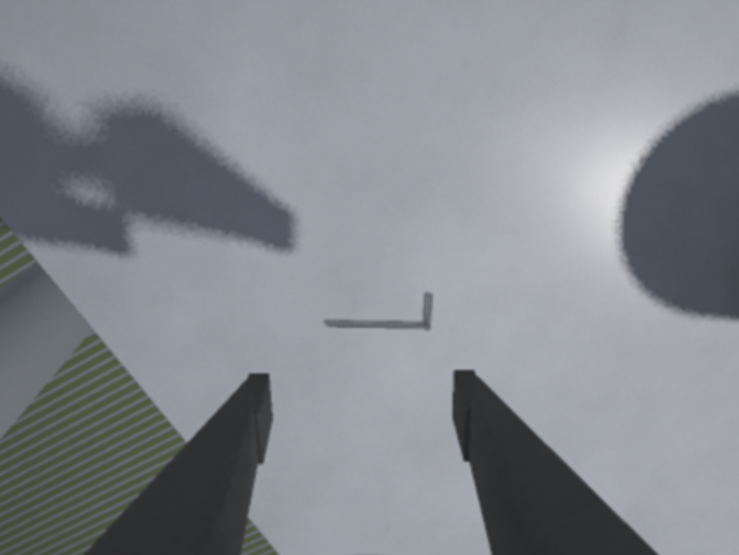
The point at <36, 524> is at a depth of 1.27 m.
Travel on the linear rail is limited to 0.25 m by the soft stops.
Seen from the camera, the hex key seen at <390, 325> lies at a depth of 0.26 m.
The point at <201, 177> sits 0.24 m from the camera.
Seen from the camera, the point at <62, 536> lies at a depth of 1.28 m.
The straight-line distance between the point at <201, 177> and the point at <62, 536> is 1.34 m.
